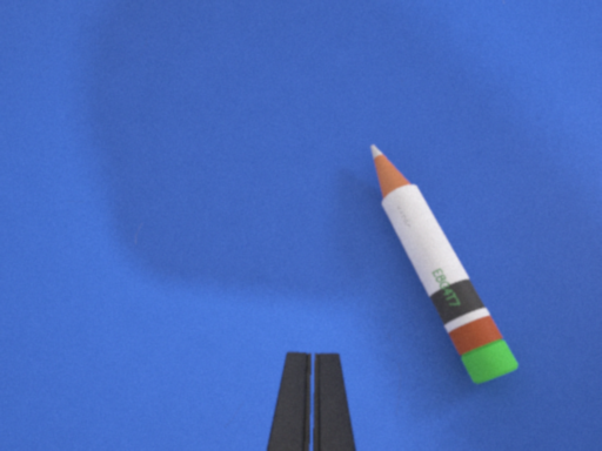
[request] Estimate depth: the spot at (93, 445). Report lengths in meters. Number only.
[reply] 0.159
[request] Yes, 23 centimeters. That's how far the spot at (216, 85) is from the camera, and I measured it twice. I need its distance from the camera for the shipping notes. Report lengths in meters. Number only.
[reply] 0.23
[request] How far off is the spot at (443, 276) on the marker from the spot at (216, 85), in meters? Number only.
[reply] 0.159
